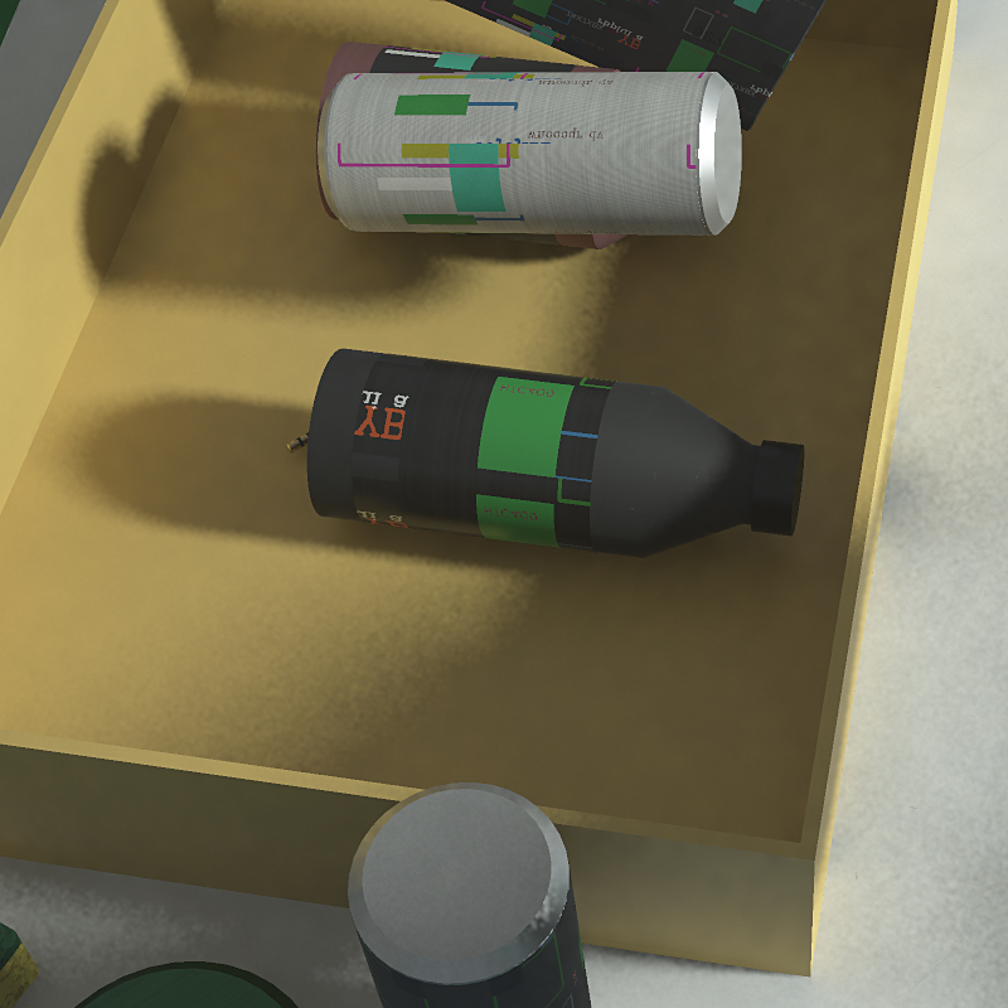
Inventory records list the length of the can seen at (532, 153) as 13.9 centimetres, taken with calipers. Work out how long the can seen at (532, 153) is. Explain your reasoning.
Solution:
Physical span ≈ 13.9 cm, as given
So the length is 13.9 cm.
